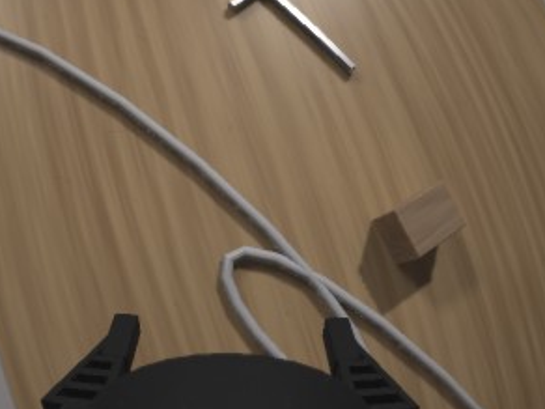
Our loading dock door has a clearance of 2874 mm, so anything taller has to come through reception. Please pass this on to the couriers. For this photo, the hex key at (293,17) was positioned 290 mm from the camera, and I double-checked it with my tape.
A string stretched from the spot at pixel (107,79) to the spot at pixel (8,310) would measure 142 mm.
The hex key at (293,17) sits 290 mm from the camera.
